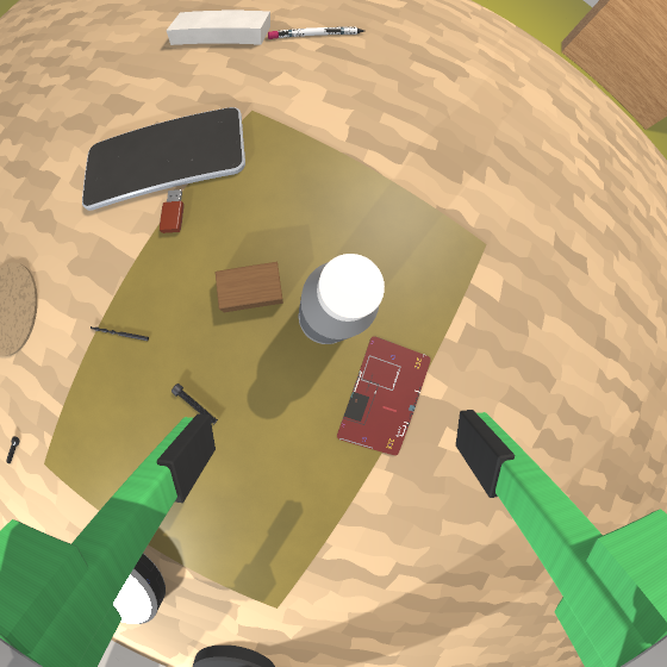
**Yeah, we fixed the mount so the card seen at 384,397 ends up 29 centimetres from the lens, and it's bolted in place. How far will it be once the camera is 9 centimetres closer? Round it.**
20 centimetres.

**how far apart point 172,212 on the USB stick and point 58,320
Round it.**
Approximately 16 centimetres.

